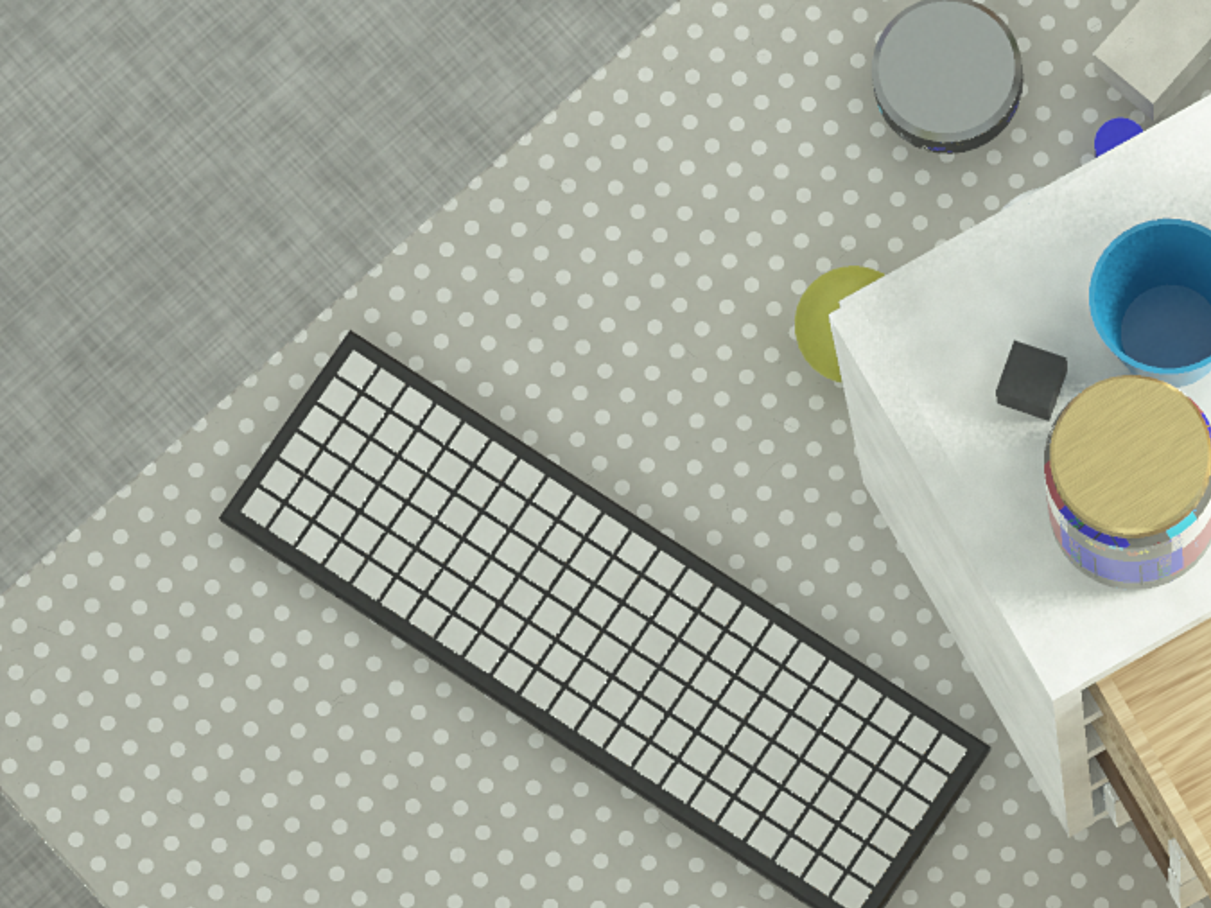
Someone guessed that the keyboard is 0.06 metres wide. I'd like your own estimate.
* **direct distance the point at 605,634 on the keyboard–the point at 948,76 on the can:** 0.37 metres
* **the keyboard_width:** 0.13 metres
